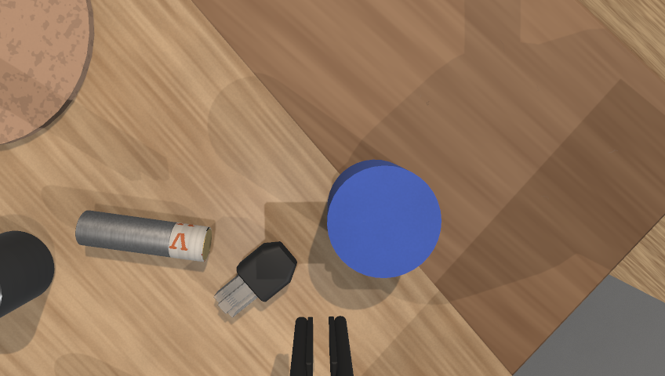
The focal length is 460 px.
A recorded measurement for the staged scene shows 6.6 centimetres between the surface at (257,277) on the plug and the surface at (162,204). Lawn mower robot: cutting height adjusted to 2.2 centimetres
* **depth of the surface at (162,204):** 25 centimetres
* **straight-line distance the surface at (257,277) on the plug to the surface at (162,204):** 6.6 centimetres
